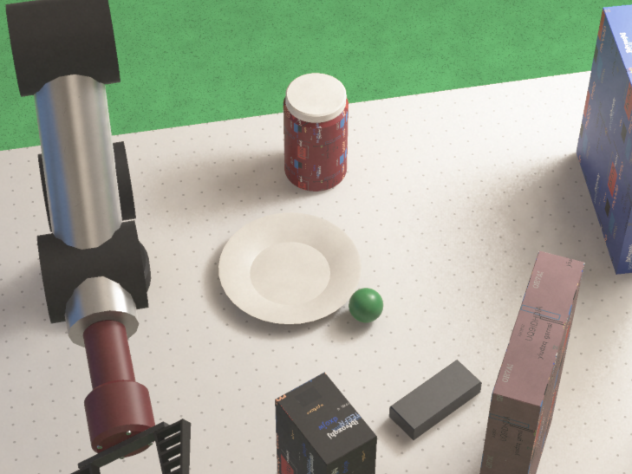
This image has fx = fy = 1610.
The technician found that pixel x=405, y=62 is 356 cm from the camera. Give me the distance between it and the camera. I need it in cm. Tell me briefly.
The distance from the camera to pixel x=405, y=62 is 356 cm.

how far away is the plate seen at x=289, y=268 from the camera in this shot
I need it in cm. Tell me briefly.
In camera coordinates, the plate seen at x=289, y=268 has a depth of 203 cm.

